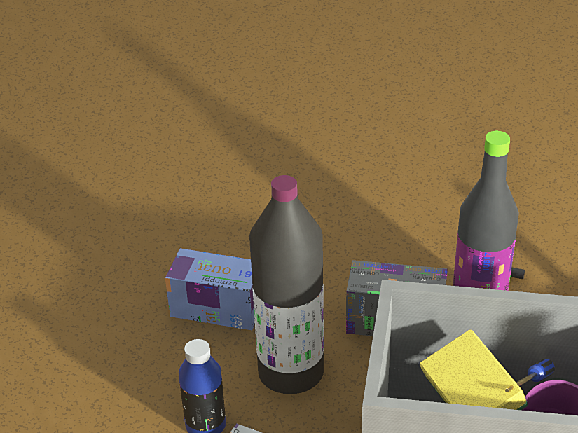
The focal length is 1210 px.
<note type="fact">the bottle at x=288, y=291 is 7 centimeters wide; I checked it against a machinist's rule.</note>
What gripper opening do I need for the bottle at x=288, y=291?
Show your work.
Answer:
Physical size ≈ 7.0 cm (from the question)
So the width is 7.0 cm.
